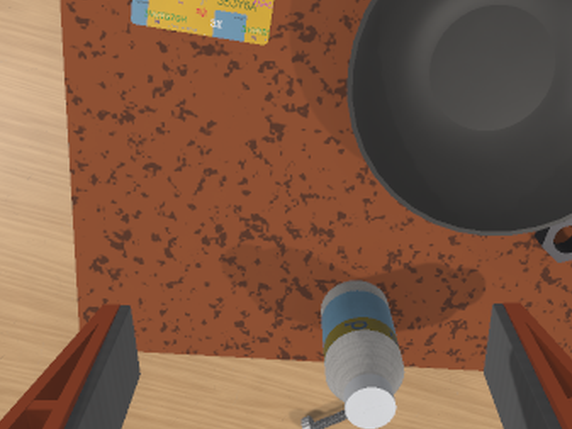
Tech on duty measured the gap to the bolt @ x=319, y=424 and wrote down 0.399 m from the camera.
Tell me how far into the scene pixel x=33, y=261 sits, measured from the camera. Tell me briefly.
The depth at pixel x=33, y=261 is 0.37 m.
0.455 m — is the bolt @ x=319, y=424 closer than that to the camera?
yes
